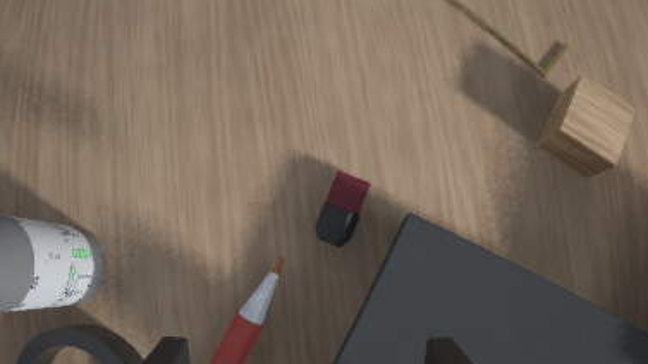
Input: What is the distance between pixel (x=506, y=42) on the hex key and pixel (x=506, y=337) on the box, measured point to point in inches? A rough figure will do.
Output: The straight-line distance between pixel (x=506, y=42) on the hex key and pixel (x=506, y=337) on the box is 7 inches.
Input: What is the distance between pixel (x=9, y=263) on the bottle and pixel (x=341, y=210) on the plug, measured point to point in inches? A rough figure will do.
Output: Taking depth into account, pixel (x=9, y=263) on the bottle and pixel (x=341, y=210) on the plug are 7 inches apart.
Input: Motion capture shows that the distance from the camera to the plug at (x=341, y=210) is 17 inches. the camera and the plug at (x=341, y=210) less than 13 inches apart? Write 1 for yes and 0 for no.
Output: 0
